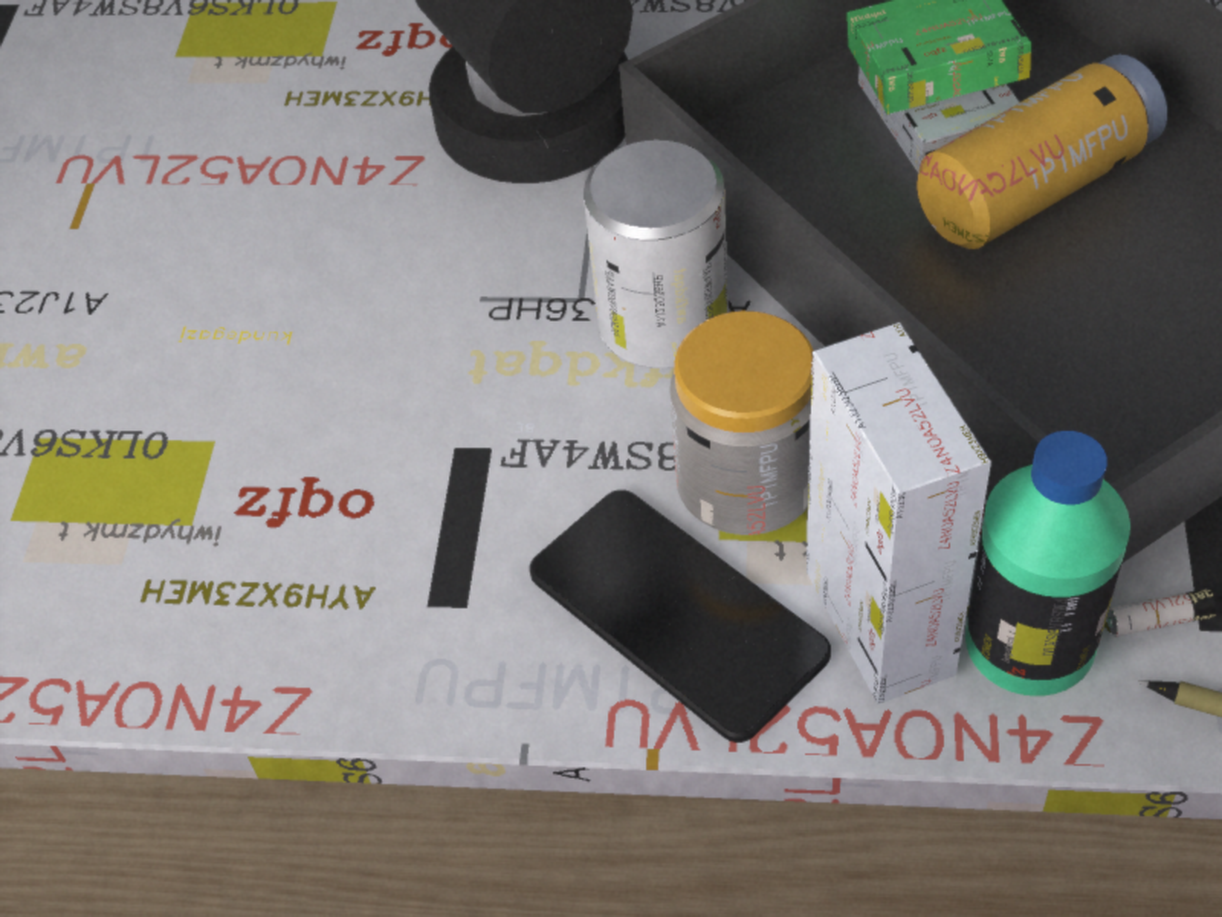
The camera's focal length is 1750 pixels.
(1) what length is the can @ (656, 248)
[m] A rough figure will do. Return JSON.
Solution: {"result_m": 0.12}
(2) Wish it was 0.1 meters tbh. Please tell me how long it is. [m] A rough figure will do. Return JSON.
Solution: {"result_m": 0.12}
